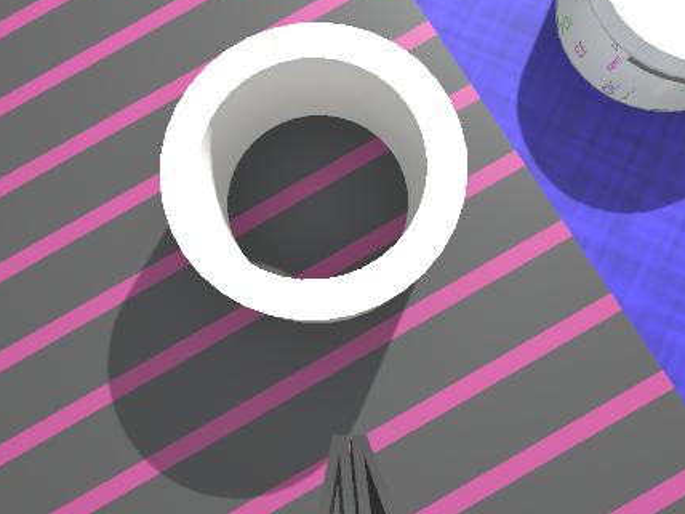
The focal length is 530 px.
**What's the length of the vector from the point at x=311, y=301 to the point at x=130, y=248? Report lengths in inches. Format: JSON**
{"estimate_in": 3.8}

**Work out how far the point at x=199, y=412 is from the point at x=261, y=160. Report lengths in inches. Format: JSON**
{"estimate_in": 4.2}

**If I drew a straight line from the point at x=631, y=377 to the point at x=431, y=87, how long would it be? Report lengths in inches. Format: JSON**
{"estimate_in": 5.3}

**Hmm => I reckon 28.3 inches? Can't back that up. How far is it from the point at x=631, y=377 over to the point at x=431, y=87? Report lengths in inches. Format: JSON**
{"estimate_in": 5.3}

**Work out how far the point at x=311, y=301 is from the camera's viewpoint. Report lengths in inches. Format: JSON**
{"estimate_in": 6.6}

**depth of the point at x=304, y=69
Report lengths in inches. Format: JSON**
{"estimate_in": 7.4}

